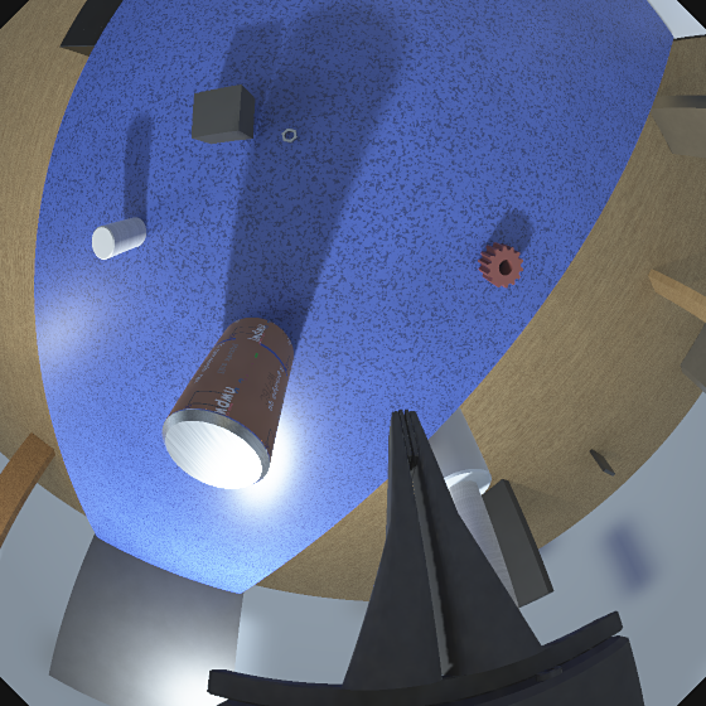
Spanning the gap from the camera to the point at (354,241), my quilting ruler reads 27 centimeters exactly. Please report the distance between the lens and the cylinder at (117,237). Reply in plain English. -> The range from the camera to the cylinder at (117,237) is 20 centimeters.
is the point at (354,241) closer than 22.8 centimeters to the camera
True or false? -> false
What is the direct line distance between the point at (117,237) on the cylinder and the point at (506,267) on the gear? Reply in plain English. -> A straight line from the point at (117,237) on the cylinder to the point at (506,267) on the gear would be 38.5 centimeters long.
